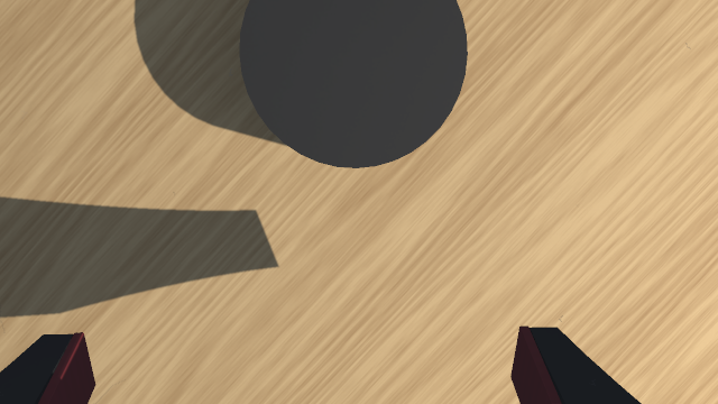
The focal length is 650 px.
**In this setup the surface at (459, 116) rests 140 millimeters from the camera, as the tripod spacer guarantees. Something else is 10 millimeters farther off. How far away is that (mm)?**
150 millimeters.

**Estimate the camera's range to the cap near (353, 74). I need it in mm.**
Approximately 118 millimeters.

